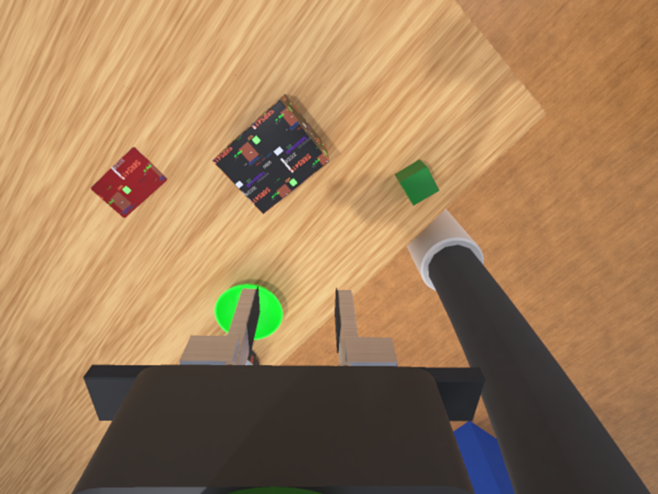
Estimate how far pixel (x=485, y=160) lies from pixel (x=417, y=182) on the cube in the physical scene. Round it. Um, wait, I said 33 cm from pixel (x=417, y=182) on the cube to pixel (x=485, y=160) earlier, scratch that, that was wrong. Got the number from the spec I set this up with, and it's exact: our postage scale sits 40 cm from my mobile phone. approximately 10 cm
